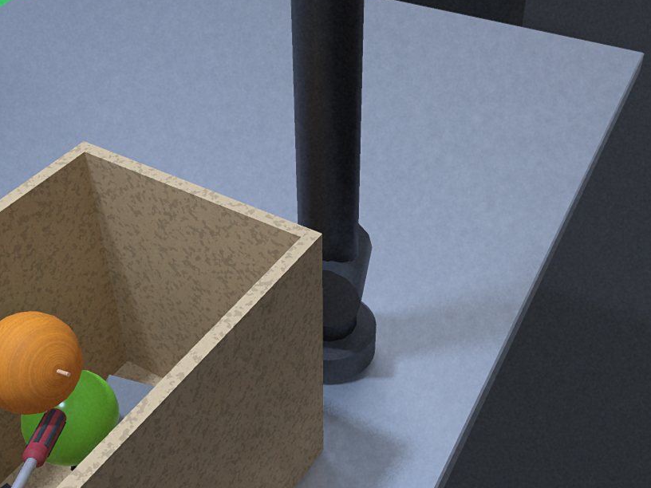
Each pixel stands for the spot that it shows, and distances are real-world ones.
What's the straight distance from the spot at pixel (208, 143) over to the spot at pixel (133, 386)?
About 43 centimetres.
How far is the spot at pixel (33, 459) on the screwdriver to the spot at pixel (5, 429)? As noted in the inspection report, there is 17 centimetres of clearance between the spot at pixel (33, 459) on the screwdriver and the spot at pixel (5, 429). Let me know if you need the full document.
17 centimetres.
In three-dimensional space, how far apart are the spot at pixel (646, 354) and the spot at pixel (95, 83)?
About 141 centimetres.
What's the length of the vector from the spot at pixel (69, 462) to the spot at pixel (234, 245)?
About 19 centimetres.
